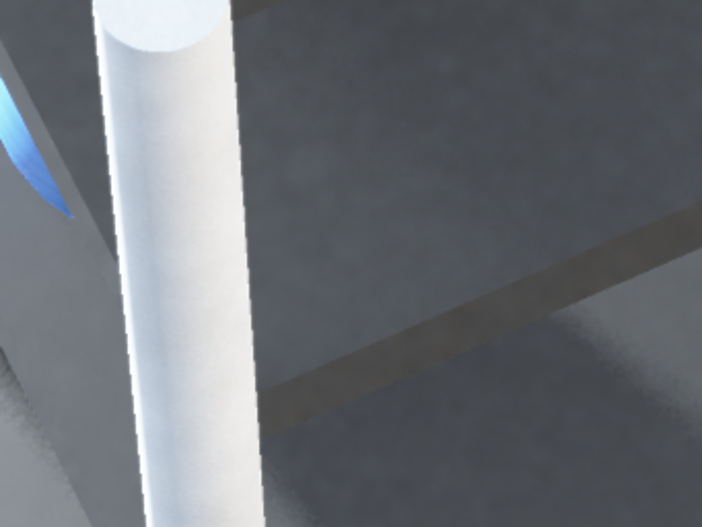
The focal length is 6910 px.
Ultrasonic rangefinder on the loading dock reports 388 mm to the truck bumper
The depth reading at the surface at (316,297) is 1132 mm.
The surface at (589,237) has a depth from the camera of 1136 mm.
